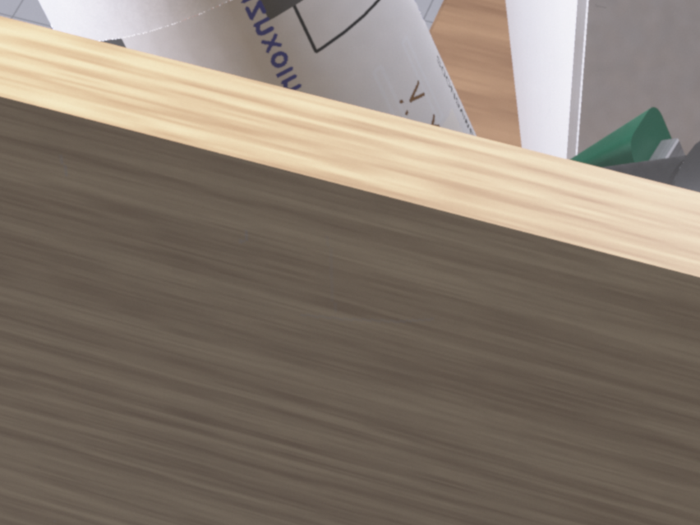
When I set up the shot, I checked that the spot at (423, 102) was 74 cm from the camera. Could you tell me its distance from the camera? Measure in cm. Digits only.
74
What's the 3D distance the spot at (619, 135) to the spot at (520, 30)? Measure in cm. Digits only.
40
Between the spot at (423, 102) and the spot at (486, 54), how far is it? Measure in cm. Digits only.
49.9
